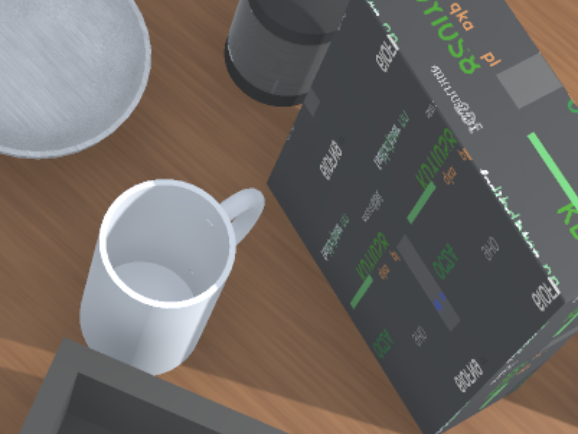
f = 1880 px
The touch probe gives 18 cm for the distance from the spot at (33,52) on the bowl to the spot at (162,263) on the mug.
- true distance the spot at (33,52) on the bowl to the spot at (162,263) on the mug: 18 cm
